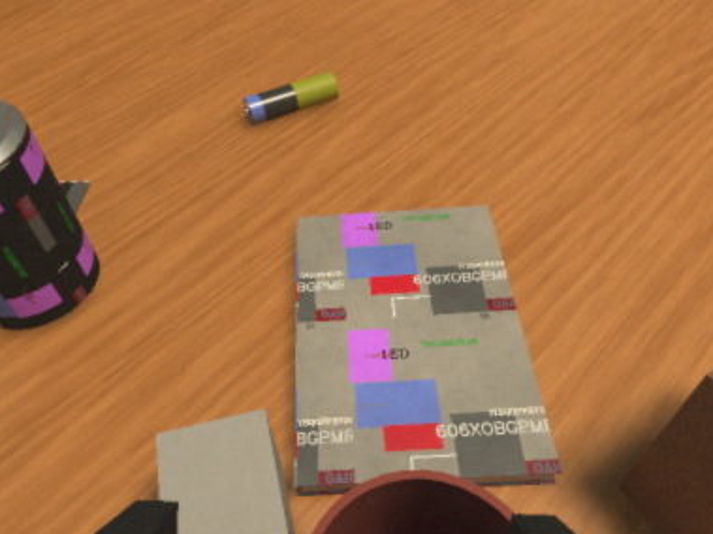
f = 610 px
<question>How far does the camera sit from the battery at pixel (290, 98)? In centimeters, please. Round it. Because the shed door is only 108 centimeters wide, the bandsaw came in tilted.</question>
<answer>46 centimeters.</answer>
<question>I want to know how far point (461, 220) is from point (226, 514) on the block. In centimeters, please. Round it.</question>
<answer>23 centimeters.</answer>
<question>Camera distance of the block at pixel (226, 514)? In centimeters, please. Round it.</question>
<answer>21 centimeters.</answer>
